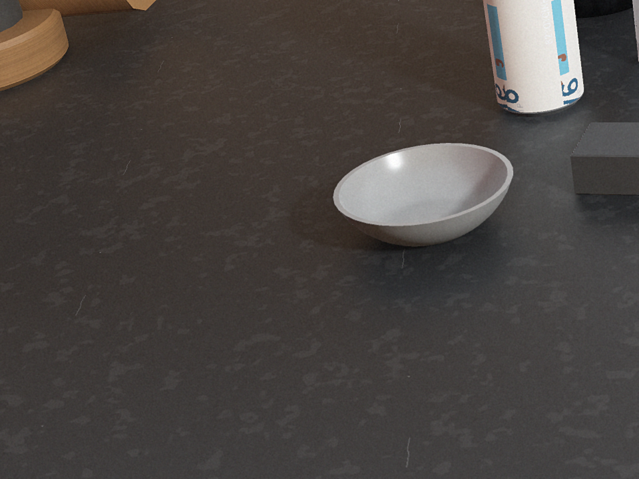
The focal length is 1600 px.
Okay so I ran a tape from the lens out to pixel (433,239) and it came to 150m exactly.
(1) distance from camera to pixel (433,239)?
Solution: About 0.824m, going by the photo. Is 150m a typo?
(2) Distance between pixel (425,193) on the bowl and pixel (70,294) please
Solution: around 0.203m
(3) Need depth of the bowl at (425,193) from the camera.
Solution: around 0.888m
